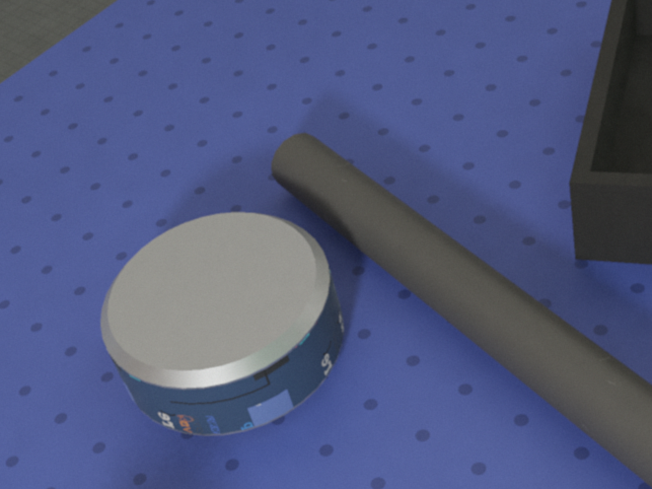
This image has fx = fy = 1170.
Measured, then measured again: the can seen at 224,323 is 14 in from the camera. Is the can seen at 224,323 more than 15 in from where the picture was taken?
No
